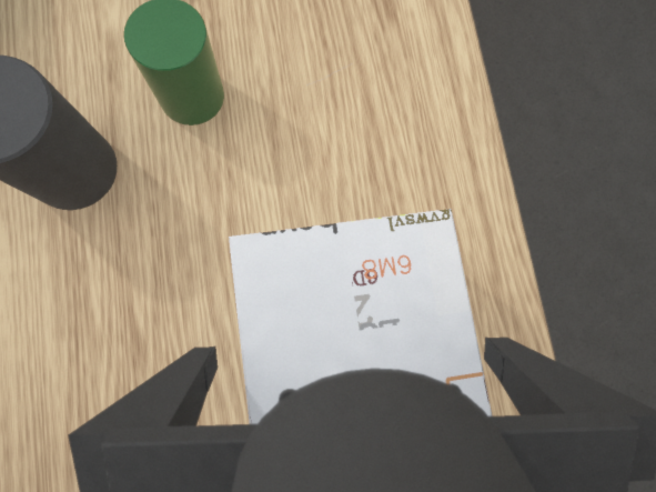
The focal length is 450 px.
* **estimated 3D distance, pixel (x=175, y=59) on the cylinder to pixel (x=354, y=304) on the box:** 12.3 cm
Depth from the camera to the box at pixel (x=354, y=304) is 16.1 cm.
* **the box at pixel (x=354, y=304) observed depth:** 16.1 cm
